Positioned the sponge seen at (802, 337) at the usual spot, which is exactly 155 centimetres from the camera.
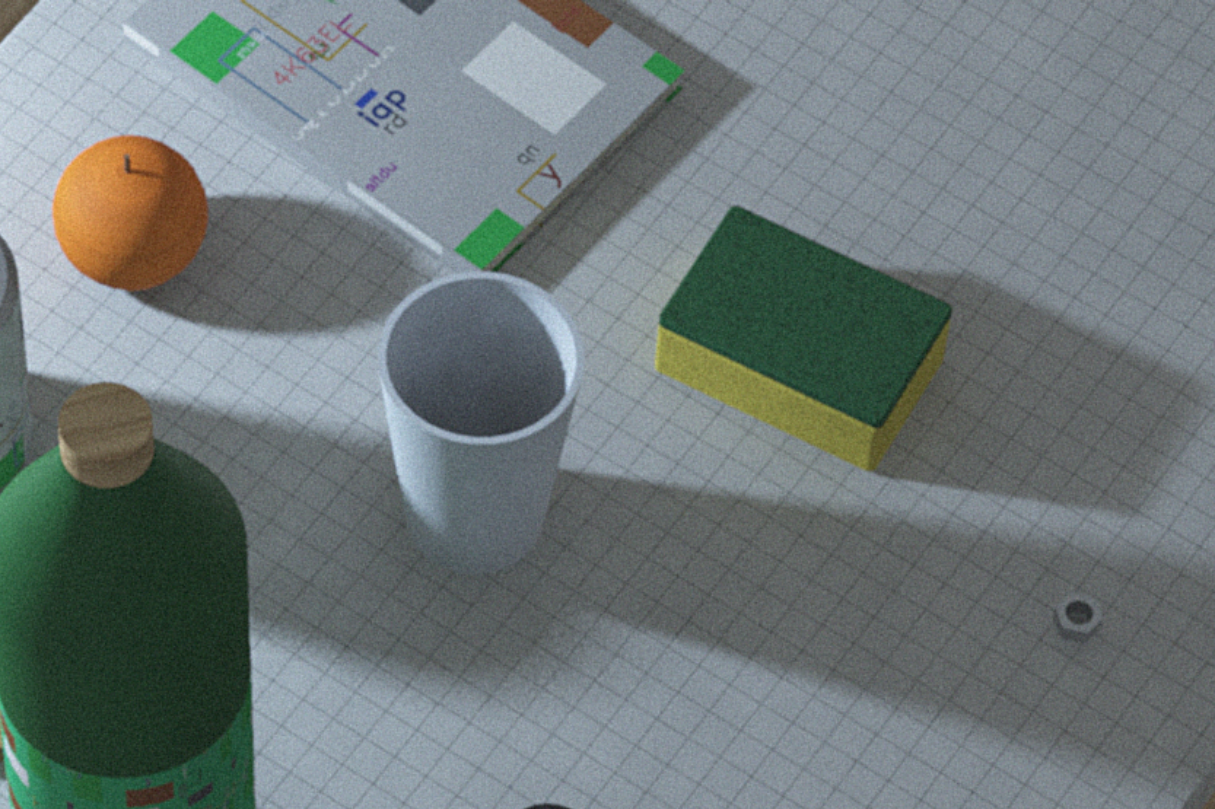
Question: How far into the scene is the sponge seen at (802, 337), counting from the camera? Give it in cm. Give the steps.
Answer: Distance = 155.0 cm (your figure)
Answer: 155.0 cm
